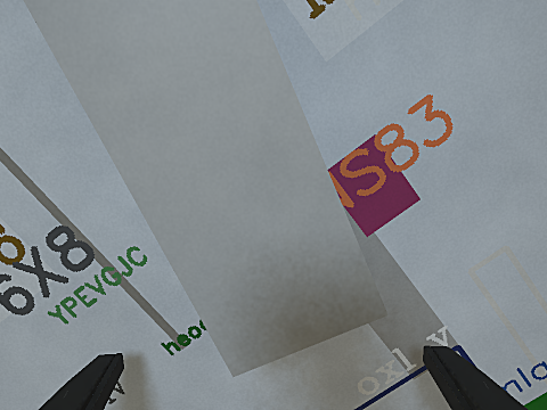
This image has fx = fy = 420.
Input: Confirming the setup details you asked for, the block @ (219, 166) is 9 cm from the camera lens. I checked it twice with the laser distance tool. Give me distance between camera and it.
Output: 9 cm.
